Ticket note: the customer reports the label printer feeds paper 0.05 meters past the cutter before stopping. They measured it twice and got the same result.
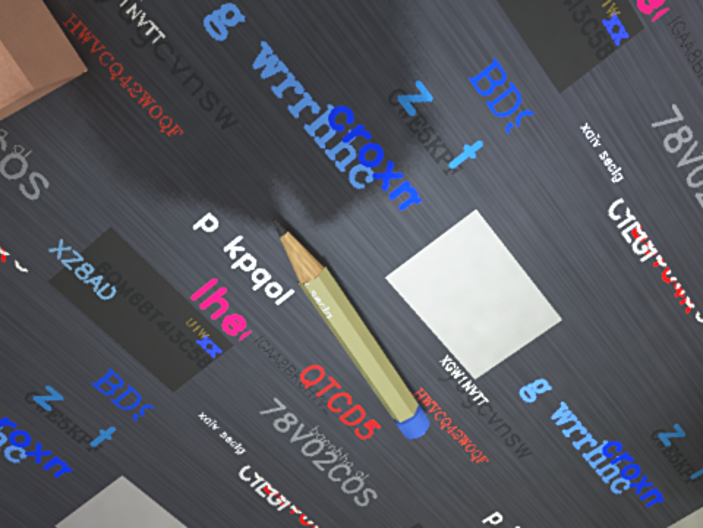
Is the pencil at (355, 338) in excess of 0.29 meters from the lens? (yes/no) No
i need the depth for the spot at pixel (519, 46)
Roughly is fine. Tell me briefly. Estimated at 0.19 meters.
